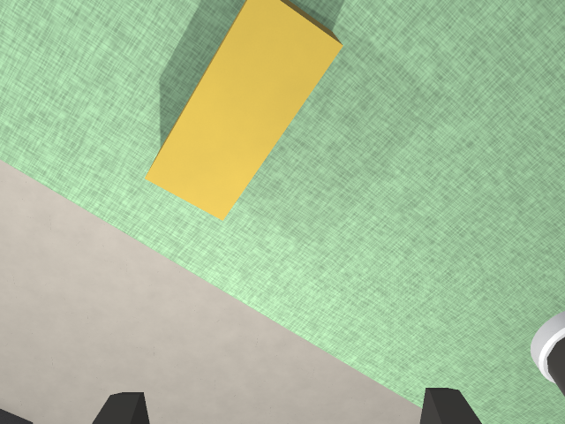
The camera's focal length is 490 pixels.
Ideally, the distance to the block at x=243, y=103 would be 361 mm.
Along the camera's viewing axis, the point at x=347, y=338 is 478 mm out.
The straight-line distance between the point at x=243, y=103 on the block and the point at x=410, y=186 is 167 mm.
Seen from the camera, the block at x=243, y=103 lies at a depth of 307 mm.
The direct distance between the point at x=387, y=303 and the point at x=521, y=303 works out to 129 mm.
